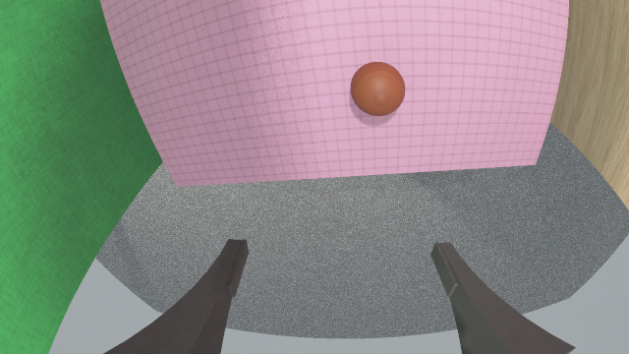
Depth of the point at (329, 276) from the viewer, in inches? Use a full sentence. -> The camera is separated from the point at (329, 276) by 94.4 inches.
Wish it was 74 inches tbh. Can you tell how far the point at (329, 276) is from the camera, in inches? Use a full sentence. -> The z-distance from the camera to the point at (329, 276) is 94.4 inches.
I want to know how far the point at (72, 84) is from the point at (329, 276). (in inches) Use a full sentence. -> Going straight from the point at (72, 84) to the point at (329, 276) covers 96.8 inches.
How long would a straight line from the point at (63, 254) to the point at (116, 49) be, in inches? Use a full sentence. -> Between the point at (63, 254) and the point at (116, 49), the distance is 13.9 inches.
